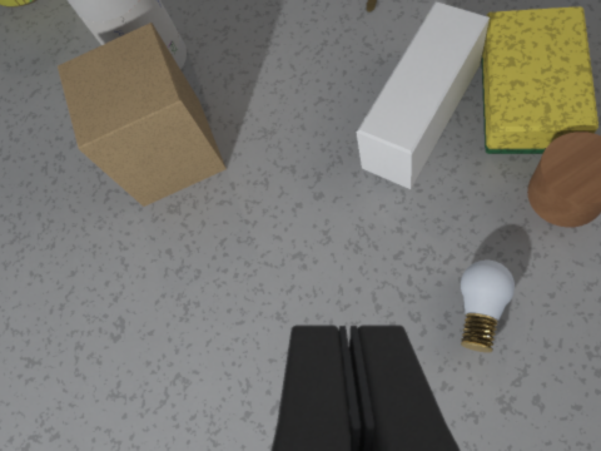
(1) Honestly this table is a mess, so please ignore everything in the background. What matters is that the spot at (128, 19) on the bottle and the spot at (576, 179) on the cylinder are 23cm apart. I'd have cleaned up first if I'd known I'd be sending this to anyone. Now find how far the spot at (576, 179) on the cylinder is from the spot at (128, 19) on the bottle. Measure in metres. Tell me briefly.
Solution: 0.23 m
